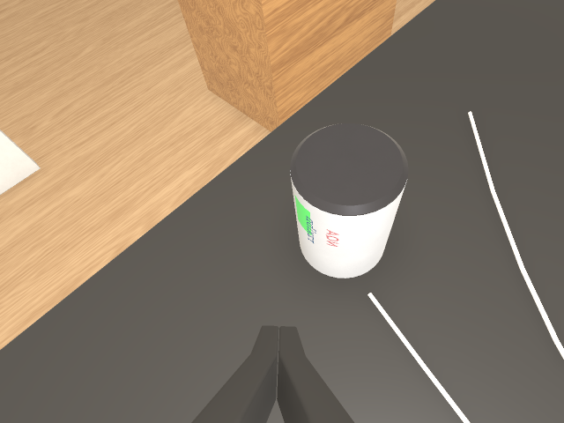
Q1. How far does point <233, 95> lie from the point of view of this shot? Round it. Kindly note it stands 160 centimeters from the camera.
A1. 160 centimeters.

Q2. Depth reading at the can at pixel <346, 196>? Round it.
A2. 22 centimeters.

